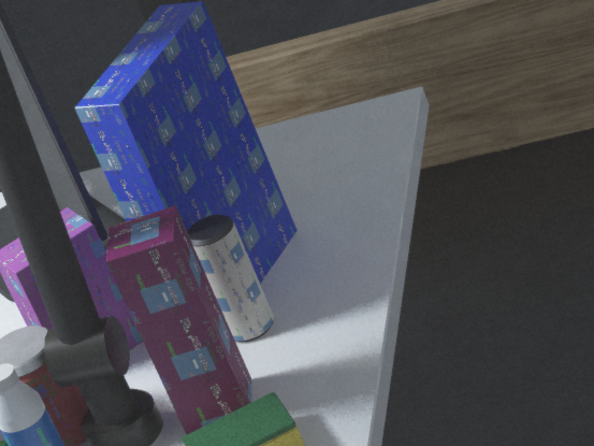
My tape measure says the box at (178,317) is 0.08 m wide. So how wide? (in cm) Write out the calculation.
Actual size ≈ 8.0 cm (as stated)
There's nothing to calculate: the width is 8.0 cm.
